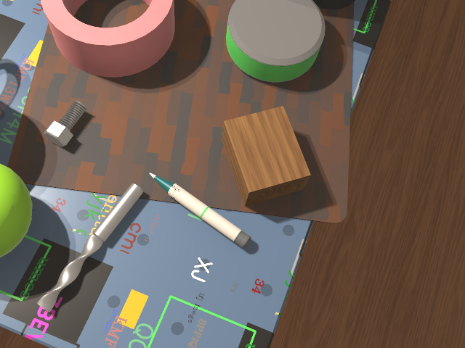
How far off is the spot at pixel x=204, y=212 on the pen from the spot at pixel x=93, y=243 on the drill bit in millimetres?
88 millimetres
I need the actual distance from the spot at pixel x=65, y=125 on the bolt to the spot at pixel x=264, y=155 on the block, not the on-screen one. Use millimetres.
163 millimetres
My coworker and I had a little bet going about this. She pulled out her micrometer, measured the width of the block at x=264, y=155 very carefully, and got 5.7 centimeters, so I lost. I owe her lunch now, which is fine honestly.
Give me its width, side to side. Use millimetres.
57 millimetres
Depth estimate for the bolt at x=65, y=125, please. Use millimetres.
455 millimetres
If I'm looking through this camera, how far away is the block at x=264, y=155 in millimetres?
438 millimetres
